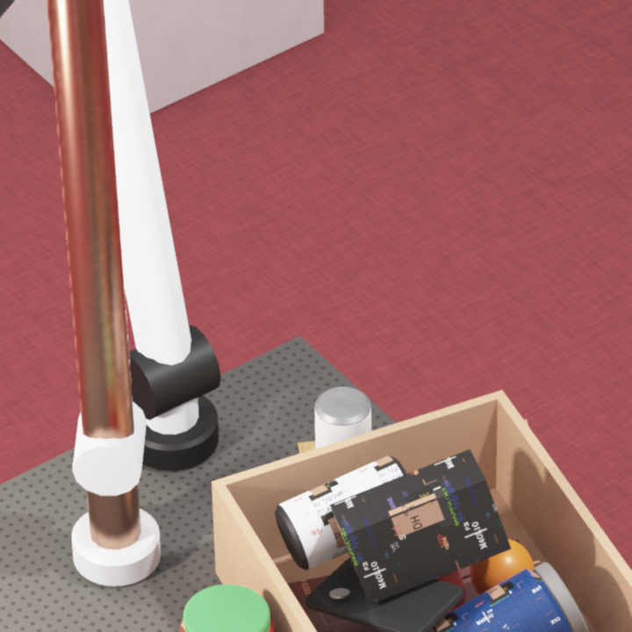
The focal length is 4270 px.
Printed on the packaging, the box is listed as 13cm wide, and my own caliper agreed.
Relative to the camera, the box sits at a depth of 364cm.
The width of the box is 13cm.
